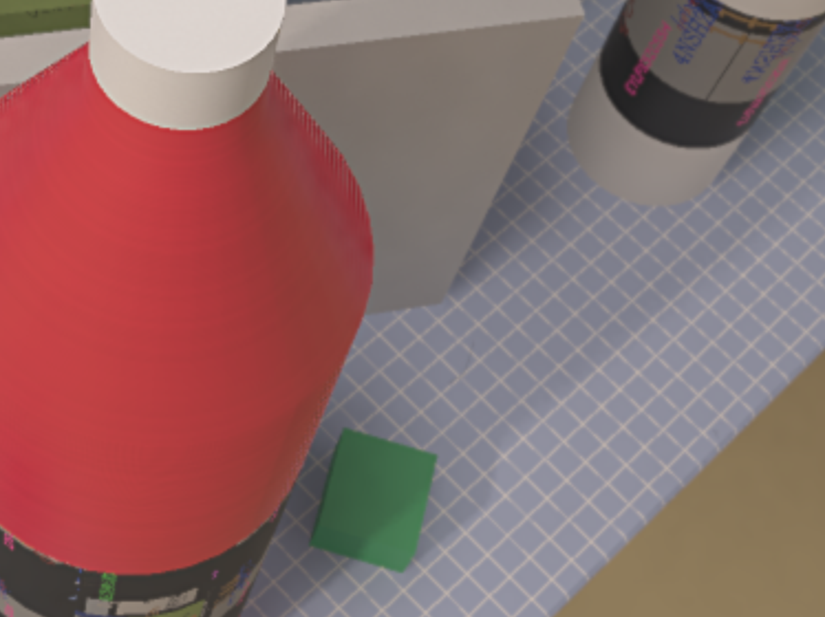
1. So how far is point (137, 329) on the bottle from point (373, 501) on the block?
Approx. 26cm
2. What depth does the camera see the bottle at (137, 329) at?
Approx. 30cm
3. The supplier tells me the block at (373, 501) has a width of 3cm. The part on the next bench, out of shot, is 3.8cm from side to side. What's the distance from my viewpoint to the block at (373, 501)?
Approx. 51cm
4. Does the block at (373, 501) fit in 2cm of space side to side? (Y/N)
N
